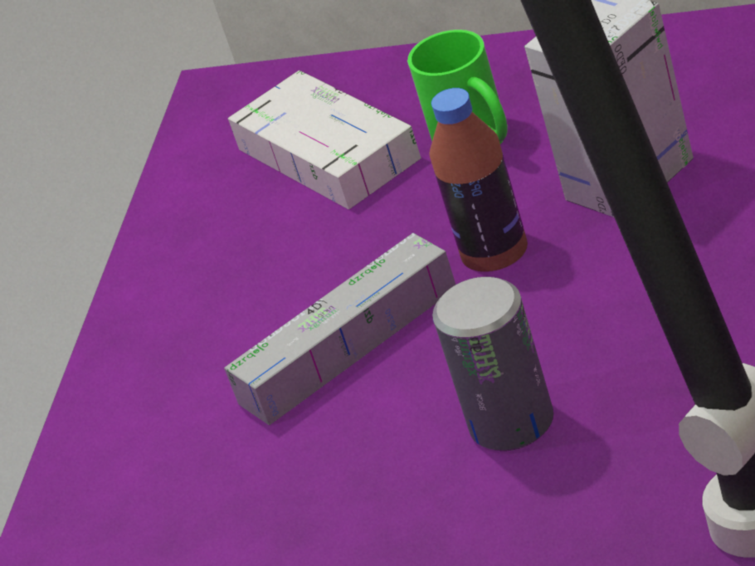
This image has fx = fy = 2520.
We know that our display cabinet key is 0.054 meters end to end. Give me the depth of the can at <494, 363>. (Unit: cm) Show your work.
Physical size ≈ 13.4 cm
Edges: (468, 280), (521, 447)
Size in pixels = √((521 − 468)² + (447 − 280)²) = 175 px
Distance from the camera = focal length × physical size ÷ size in pixels = 2520 × 13.4 ÷ 175 = 193.0 cm
